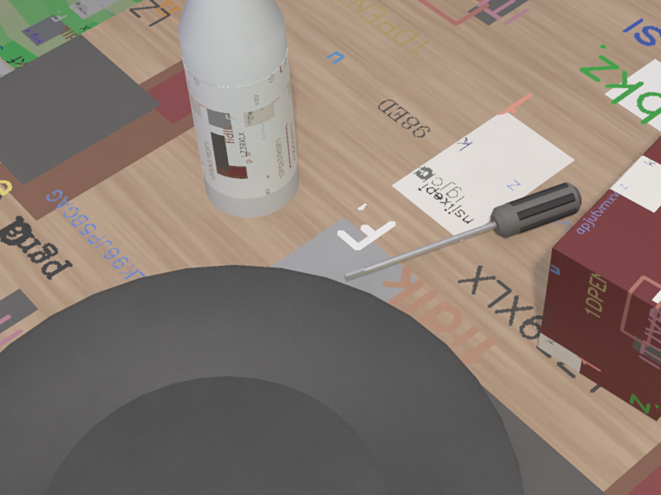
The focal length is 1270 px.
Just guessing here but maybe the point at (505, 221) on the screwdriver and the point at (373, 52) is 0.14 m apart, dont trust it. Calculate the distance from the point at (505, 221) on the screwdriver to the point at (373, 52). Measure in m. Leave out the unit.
0.16
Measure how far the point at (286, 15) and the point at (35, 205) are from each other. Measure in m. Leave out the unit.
0.197
